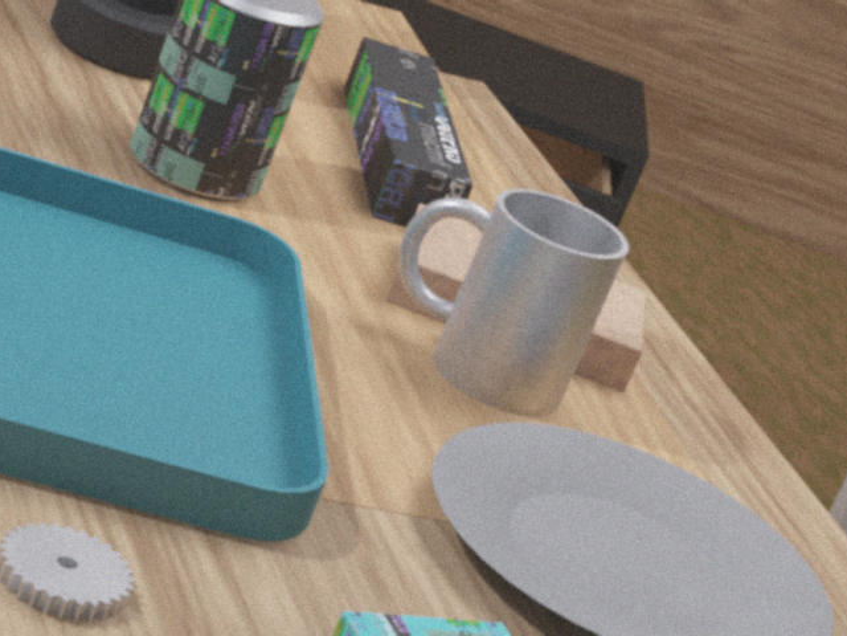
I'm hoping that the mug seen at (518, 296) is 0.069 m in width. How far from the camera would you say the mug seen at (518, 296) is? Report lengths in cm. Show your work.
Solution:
Physical size ≈ 10.5 cm
Opposite edges: (399, 246), (591, 330)
Size in the image = √((591 - 399)² + (330 - 246)²) = 210 px
Focal length ≈ 2520 px
Depth = focal length · physical size / size in the image = 2520 · 10.5 / 210 = 126.0 cm
